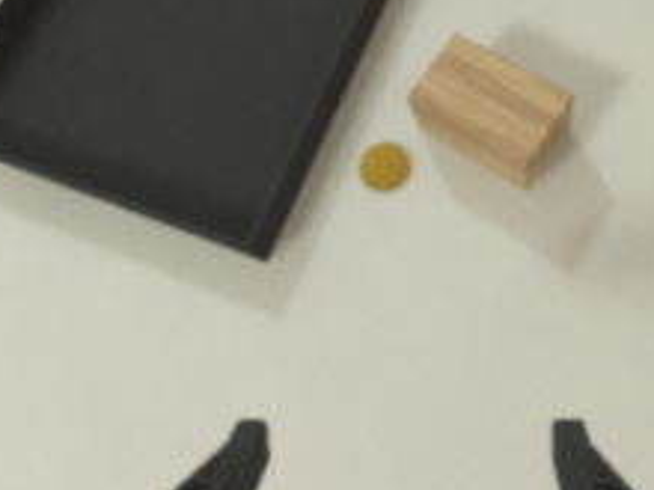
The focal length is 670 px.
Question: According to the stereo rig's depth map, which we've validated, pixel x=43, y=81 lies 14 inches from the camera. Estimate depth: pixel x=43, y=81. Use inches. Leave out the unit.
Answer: 14

